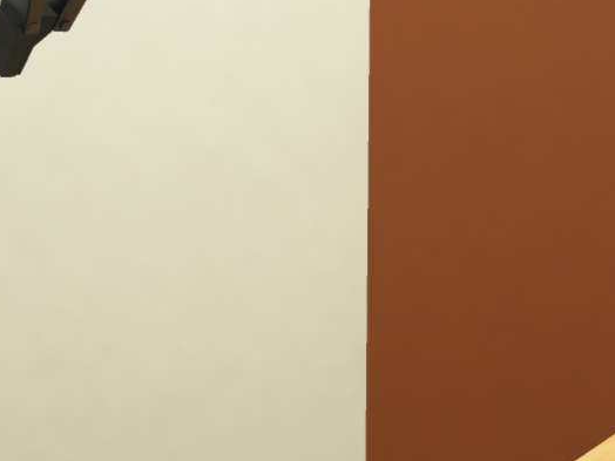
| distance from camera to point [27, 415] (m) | 4.05 |
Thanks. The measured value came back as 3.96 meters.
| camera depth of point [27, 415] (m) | 3.96 |
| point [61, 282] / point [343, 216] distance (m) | 0.33 |
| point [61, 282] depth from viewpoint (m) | 3.91 |
